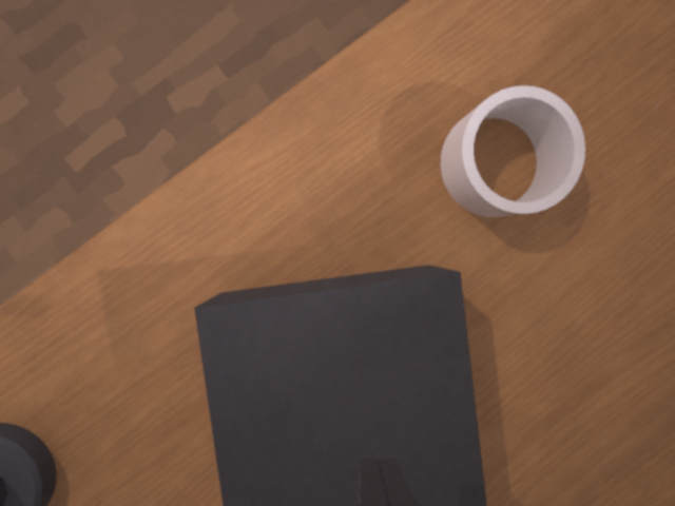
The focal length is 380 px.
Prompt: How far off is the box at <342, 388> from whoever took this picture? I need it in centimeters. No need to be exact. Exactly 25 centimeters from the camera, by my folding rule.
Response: 25 centimeters

